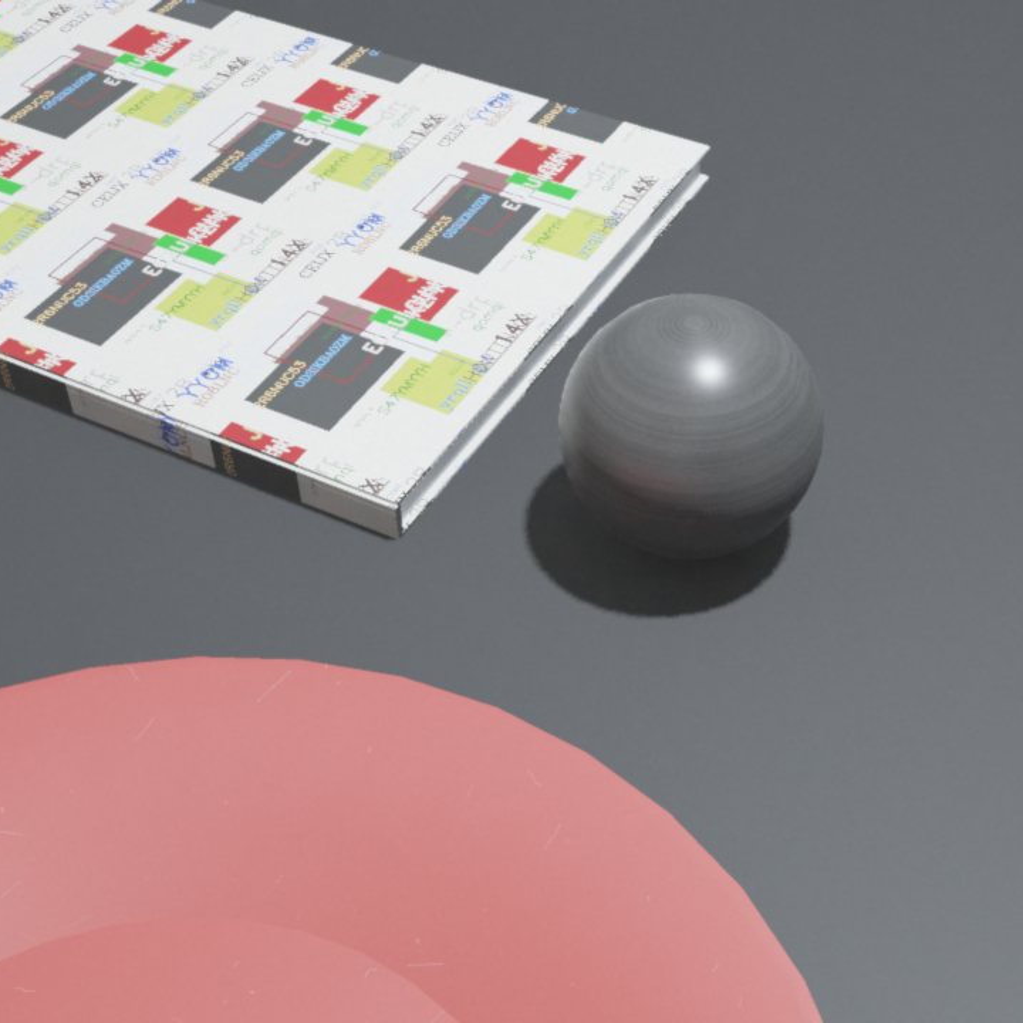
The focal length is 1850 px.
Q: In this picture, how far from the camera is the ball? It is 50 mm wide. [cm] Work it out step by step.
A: Physical size = 5.0 cm (given)
Opposite edges: (559, 426), (823, 426)
Apparent size = 823 - 559 = 264 px
Distance from the camera = focal length * physical size / apparent size = 1850 * 5.0 / 264 = 35.0 cm
